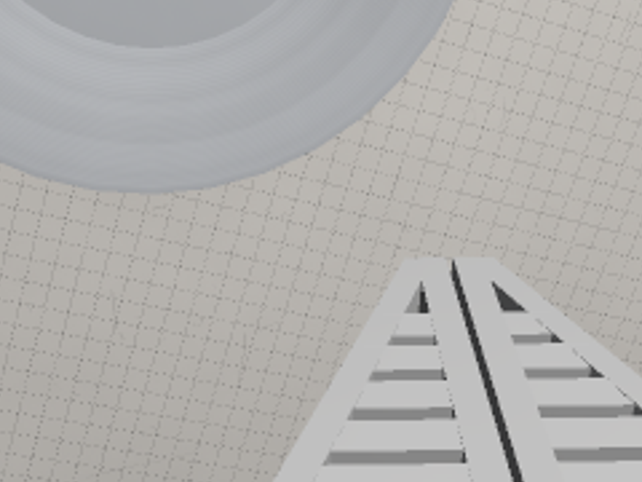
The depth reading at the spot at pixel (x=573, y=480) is 7 cm.
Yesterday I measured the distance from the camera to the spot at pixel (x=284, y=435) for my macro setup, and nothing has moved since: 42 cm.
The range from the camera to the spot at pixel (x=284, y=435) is 42 cm.
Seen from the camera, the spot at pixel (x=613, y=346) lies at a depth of 44 cm.
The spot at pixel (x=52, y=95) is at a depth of 33 cm.
